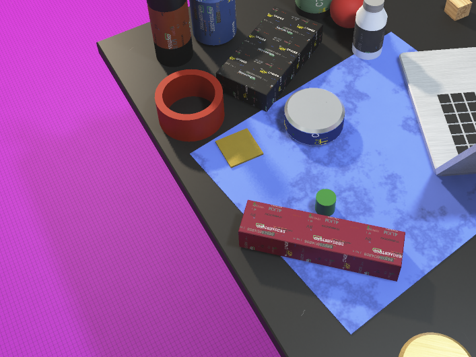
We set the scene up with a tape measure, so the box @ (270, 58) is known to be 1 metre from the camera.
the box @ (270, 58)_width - 0.09 metres
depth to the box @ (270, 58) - 1 metre
